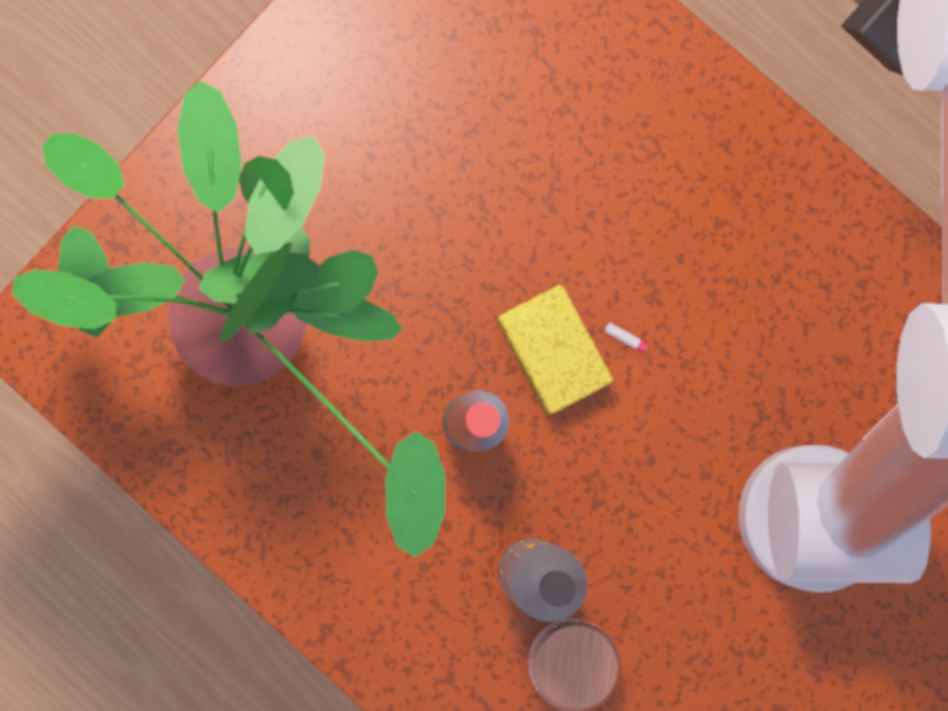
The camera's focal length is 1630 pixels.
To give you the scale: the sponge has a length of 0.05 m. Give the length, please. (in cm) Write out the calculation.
Physical span = 5.0 cm (given)
No estimate is needed, so the answer is 5.0 cm.
